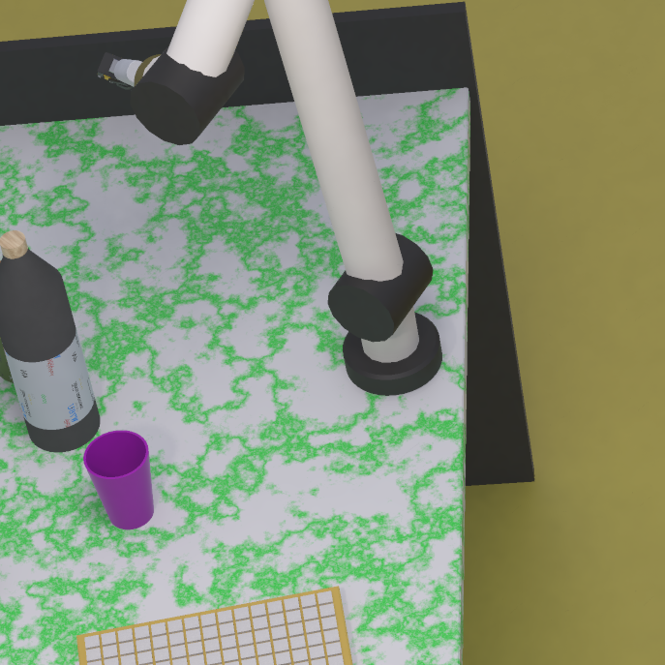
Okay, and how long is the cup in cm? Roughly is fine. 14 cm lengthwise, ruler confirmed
14
